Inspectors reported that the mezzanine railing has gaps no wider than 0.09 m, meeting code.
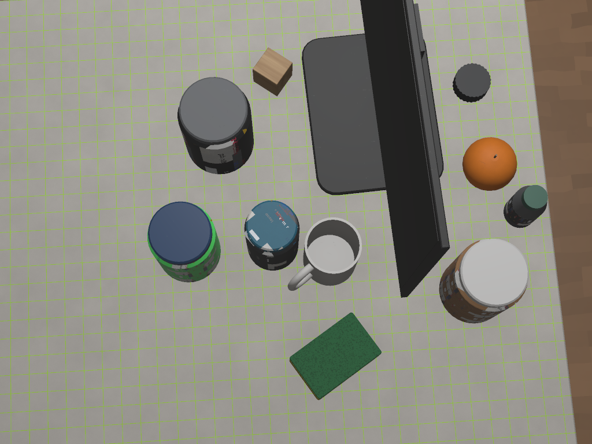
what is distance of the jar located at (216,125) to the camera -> I'd estimate 1.21 m.
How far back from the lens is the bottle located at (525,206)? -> The depth is 1.26 m.
